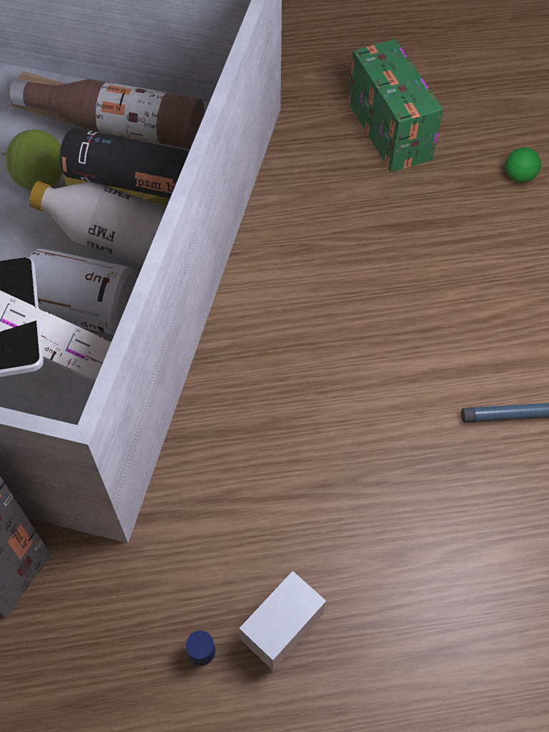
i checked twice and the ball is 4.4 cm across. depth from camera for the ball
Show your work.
Real size ≈ 4.4 cm (given)
Opposite edges: (505, 165), (540, 165)
Size in the image = 540 − 505 = 35 px
Focal length ≈ 900 px
Distance = focal length × real size / size in the image = 900 × 4.4 / 35 = 113.1 cm
